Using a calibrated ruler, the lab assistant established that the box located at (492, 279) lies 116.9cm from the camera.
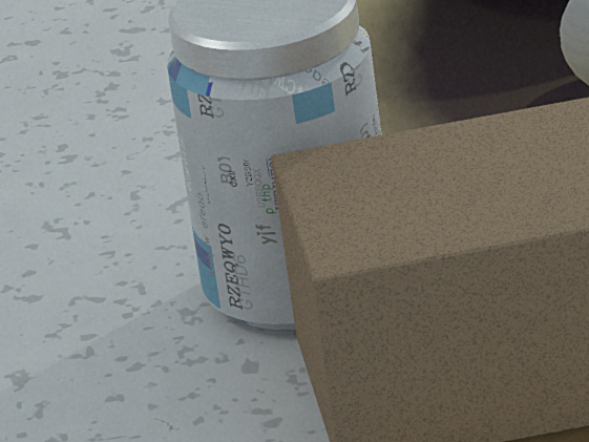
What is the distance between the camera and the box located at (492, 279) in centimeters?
116.9cm.

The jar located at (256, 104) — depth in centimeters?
123.3cm.

